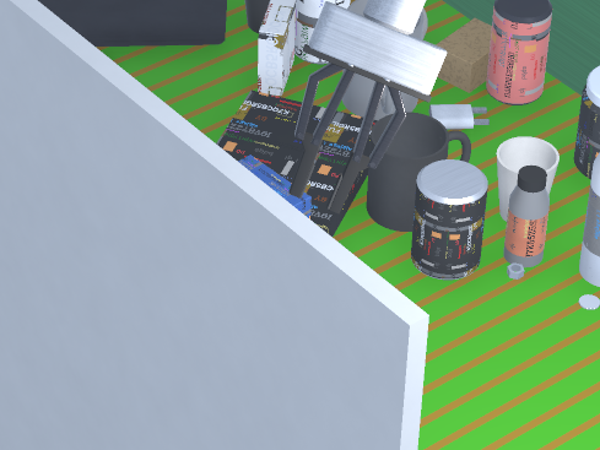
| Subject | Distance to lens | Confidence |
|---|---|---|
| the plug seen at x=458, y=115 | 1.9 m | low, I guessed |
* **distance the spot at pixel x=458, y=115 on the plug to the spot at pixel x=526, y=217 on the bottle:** 0.26 m
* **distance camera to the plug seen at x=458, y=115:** 2.74 m
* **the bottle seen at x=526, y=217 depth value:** 2.52 m
